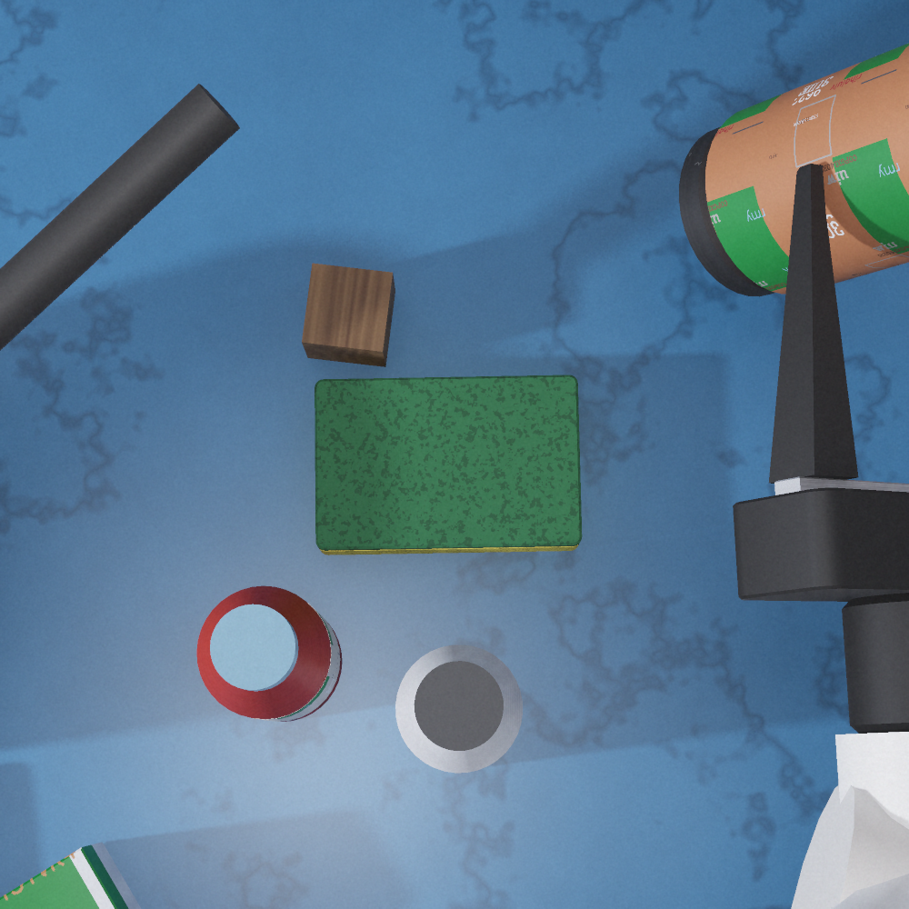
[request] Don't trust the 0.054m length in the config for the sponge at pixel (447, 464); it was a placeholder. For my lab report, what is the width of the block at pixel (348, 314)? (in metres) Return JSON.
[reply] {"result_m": 0.034}
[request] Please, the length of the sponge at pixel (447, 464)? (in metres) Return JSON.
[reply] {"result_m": 0.106}
